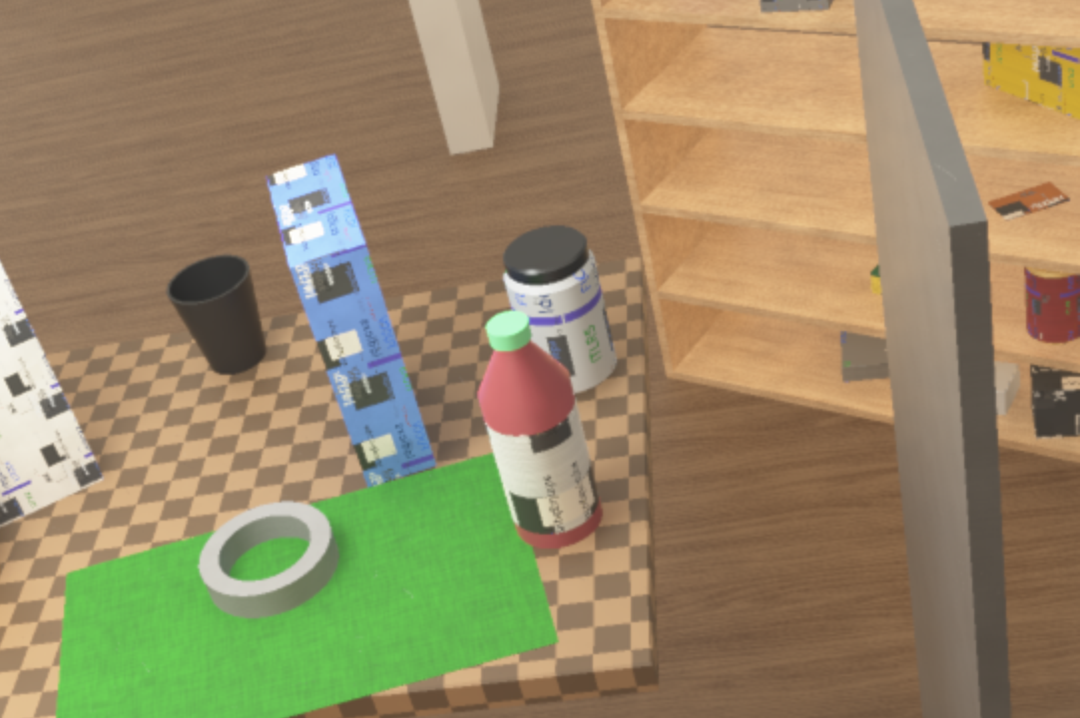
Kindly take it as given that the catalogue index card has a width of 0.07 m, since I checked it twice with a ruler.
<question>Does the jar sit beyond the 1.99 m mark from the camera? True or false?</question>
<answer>False</answer>
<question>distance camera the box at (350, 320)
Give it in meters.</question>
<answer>1.26</answer>
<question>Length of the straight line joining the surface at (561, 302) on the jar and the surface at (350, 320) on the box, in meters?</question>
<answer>0.18</answer>
